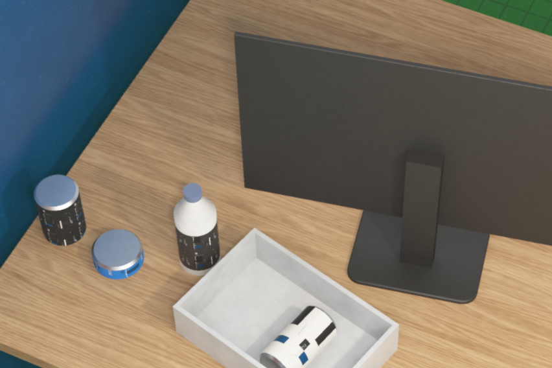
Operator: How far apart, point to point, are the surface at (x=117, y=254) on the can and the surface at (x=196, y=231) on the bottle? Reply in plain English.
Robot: Approximately 0.5 feet.
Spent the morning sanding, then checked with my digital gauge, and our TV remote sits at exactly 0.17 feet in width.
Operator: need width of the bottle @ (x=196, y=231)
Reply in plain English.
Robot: 0.2 feet wide.
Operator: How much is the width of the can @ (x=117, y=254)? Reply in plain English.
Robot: It's about 0.3 feet across.
